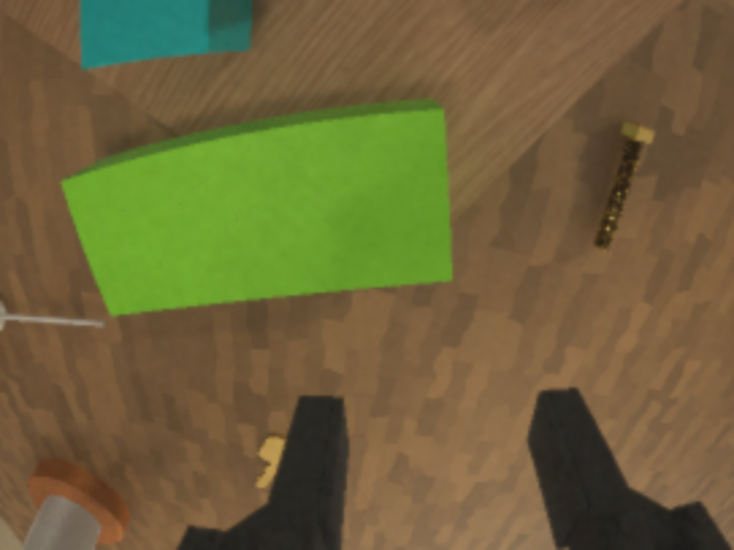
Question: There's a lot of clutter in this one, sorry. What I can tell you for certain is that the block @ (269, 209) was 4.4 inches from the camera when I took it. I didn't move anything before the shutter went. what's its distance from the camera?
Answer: 4.4 inches

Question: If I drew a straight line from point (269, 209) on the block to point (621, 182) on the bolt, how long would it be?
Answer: 4 inches

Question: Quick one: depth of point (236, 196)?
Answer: 4.3 inches

